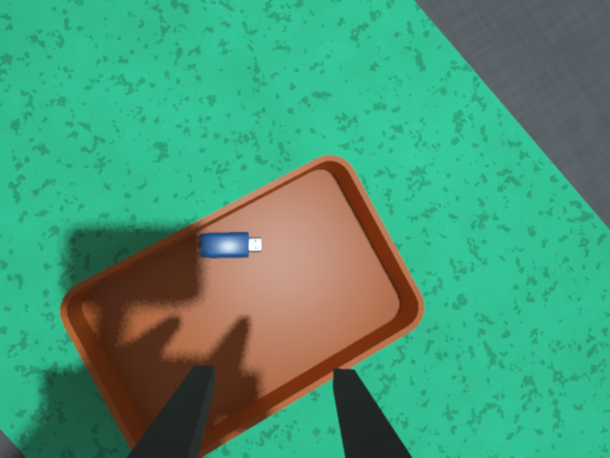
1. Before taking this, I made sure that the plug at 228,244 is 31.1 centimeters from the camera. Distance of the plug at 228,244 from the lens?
31.1 centimeters
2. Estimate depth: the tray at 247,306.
31.7 centimeters
